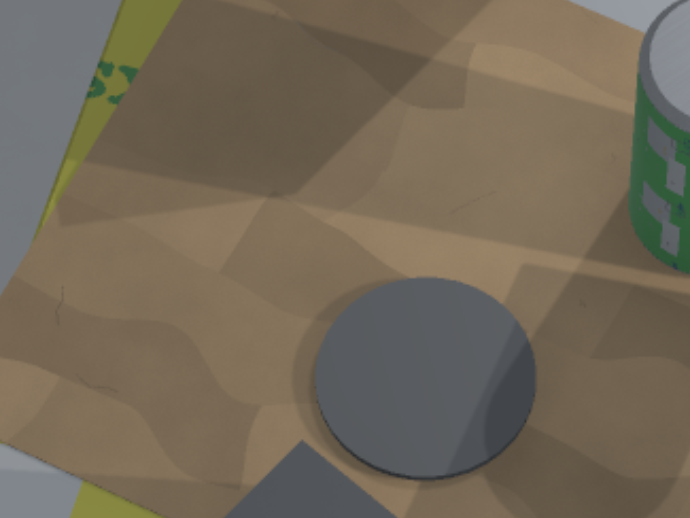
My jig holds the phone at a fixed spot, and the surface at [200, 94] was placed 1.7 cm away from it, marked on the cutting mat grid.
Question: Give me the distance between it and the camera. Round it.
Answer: Roughly 1.7 m. The 1.7 cm figure must have the wrong number or unit.

